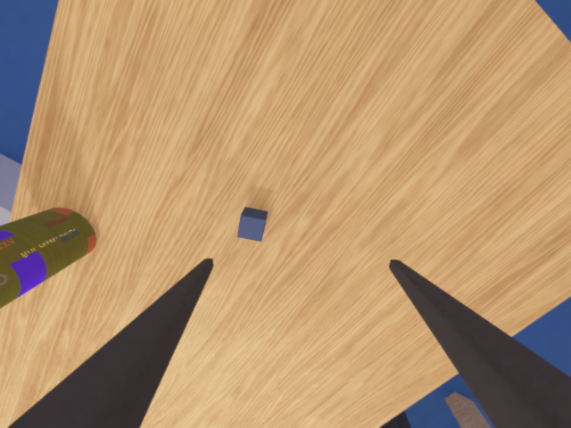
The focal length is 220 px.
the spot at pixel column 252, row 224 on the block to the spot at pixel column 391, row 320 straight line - 21 cm
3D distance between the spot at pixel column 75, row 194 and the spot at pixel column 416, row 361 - 44 cm
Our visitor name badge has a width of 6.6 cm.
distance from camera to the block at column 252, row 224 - 19 cm
